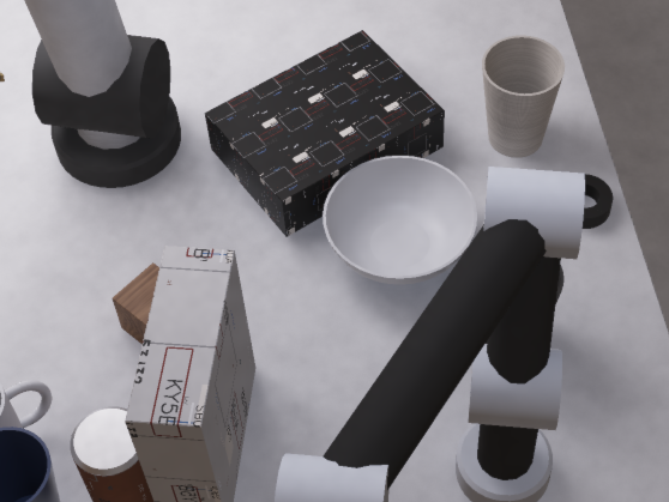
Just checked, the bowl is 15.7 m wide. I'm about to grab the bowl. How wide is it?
That 15.7 m doesn't fit this picture. I'd estimate 15.7 centimetres.

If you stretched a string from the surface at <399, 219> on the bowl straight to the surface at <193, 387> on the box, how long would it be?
around 40.9 centimetres

